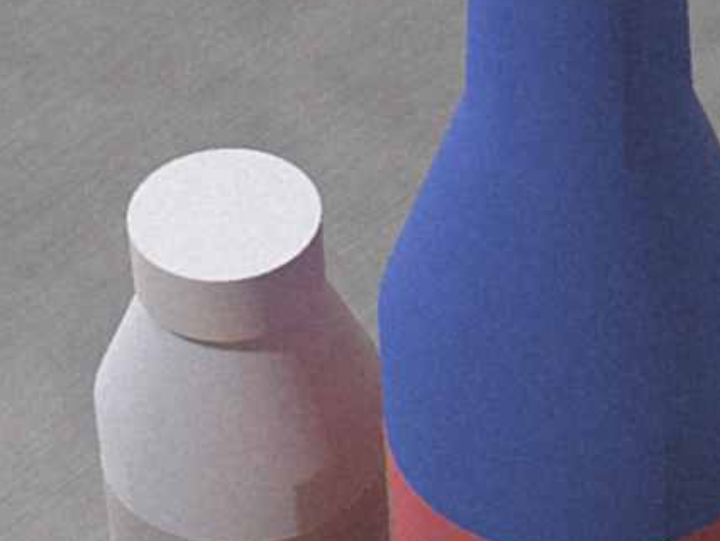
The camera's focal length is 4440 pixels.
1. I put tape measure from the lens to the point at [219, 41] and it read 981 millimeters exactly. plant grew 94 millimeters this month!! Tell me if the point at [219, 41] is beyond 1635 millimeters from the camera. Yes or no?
no
